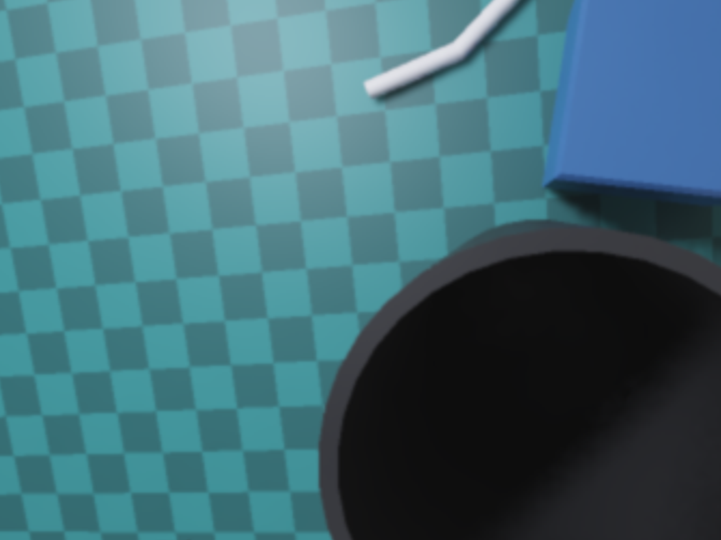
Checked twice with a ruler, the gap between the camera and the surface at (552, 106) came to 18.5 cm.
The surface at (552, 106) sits 18.5 cm from the camera.
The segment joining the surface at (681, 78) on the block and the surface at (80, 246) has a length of 20.9 cm.
